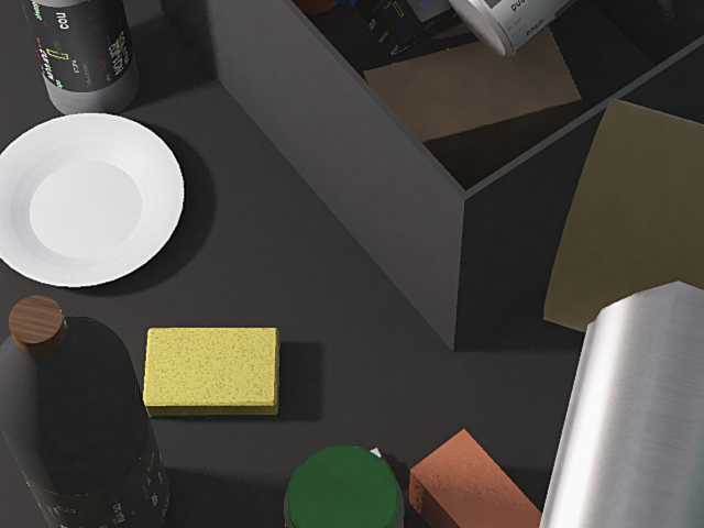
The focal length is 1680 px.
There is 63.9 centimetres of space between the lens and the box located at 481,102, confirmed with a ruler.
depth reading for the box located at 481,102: 63.9 centimetres.
